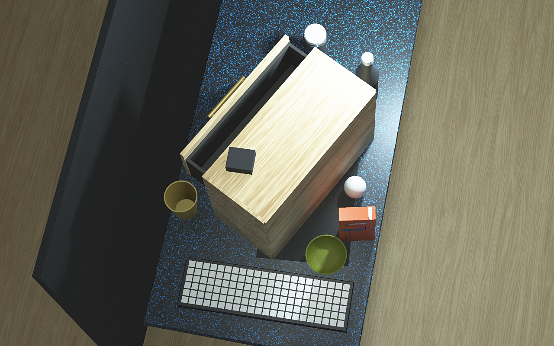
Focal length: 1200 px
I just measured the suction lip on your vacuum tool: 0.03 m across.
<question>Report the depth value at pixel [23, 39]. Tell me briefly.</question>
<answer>Close to 4.39 m.</answer>
